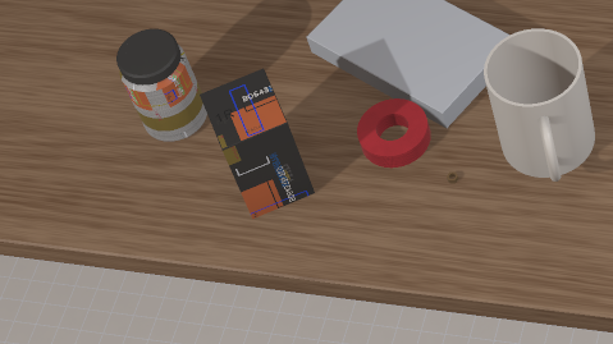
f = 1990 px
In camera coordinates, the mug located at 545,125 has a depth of 5.8 feet.
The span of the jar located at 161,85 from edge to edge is 0.2 feet.
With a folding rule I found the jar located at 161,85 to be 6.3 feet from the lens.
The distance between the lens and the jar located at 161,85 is 6.3 feet.
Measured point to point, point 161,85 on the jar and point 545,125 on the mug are 1.3 feet apart.
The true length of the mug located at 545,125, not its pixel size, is 0.5 feet.
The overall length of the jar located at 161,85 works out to 0.4 feet.
